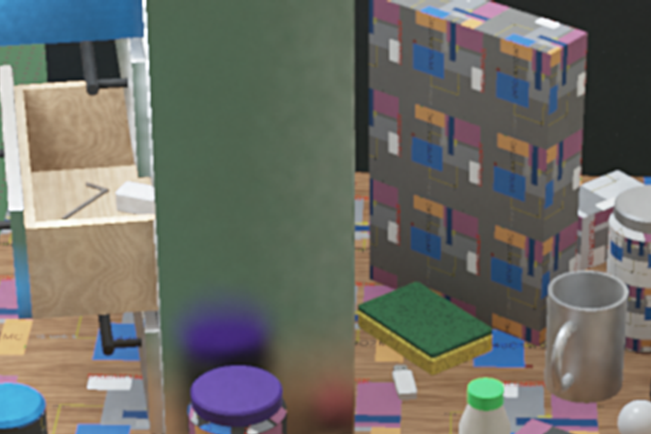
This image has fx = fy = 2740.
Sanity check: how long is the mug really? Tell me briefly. around 0.12 m
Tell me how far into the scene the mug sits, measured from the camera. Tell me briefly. About 2.42 m.
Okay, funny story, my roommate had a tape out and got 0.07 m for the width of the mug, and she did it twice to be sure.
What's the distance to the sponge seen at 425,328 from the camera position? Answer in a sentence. It's 2.58 m away.
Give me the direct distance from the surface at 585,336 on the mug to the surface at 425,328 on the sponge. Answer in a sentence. I get 0.18 m.
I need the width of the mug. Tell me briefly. 0.07 m, as you mentioned.
